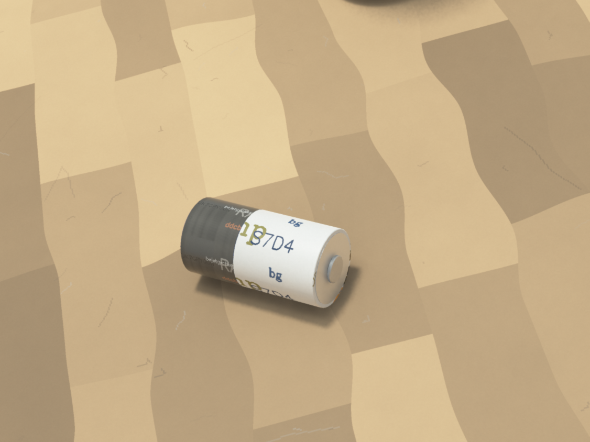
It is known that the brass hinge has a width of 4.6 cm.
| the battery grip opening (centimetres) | 2.5 |
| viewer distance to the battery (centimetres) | 42.1 |
